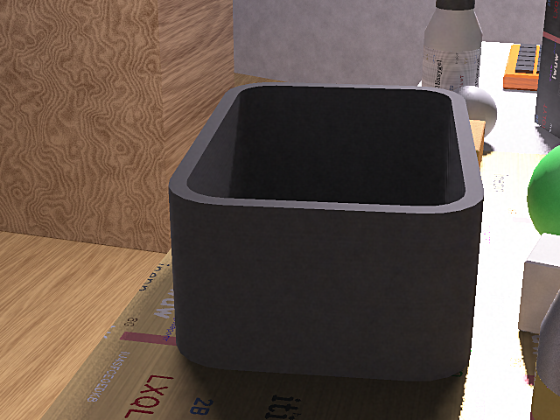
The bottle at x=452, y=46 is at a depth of 74 centimeters.
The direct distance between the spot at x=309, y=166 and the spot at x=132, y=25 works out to 204.9 centimeters.
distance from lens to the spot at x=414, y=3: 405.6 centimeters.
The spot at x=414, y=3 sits 405.6 centimeters from the camera.
